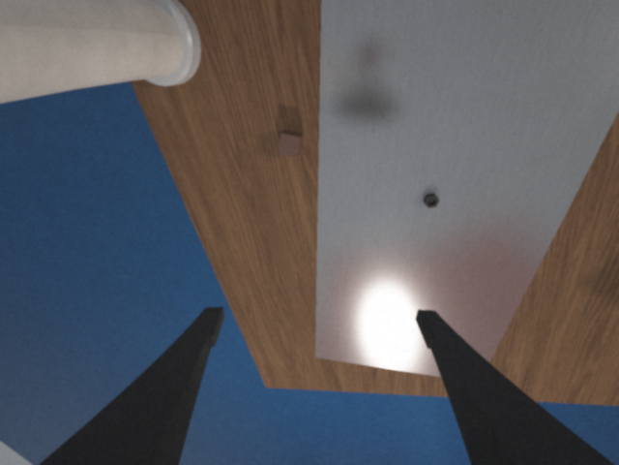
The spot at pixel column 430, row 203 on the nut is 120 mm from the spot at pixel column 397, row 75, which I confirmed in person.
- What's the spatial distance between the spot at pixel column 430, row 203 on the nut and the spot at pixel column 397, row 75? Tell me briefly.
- I get 120 mm.
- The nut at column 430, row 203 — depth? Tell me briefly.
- Depth: 282 mm.
